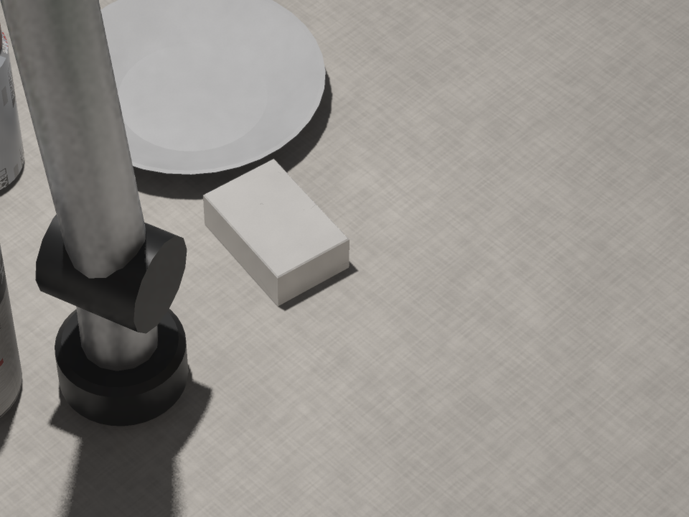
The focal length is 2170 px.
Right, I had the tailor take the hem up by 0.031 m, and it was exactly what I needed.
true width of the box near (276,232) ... 0.06 m
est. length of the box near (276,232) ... 0.08 m
